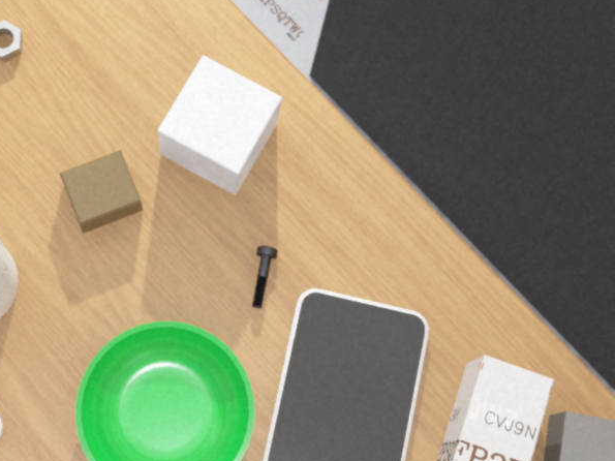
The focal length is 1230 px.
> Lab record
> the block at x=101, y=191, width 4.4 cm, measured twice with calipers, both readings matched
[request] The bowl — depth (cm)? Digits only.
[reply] 81.9
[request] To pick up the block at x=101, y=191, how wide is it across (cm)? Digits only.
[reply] 4.4
